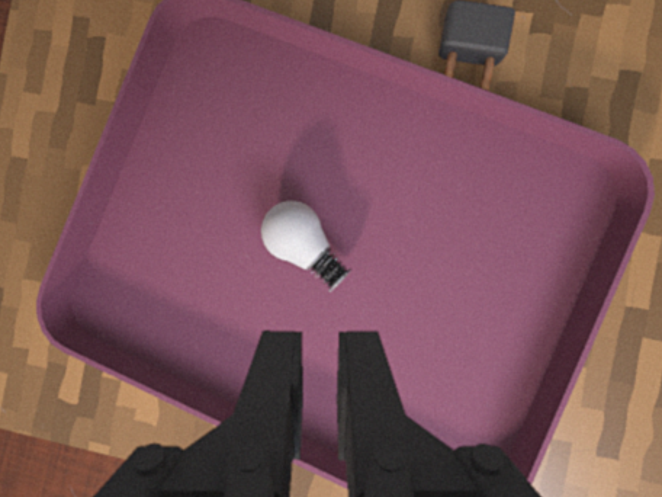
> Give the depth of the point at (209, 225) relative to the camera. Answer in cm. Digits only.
22.1
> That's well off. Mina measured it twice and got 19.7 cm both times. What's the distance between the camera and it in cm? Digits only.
19.7
